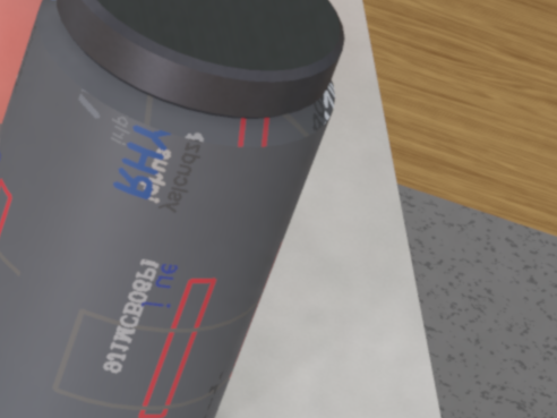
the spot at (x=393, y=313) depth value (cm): 99.2
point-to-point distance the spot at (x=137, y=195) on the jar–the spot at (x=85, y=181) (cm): 1.4
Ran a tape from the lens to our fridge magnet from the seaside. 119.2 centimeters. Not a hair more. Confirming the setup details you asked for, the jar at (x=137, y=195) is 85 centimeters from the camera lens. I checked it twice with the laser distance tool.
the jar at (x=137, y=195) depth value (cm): 85
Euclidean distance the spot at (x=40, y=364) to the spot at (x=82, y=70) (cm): 8.9
